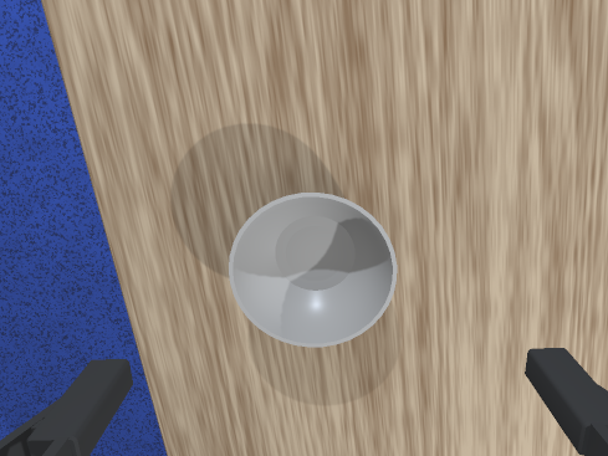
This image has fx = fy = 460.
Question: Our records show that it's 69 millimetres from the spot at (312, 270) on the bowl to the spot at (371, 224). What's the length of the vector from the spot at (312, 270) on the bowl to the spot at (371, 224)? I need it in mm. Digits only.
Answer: 69

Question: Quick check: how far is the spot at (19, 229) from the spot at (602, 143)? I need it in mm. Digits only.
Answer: 1113

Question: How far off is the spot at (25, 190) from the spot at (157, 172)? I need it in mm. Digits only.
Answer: 829

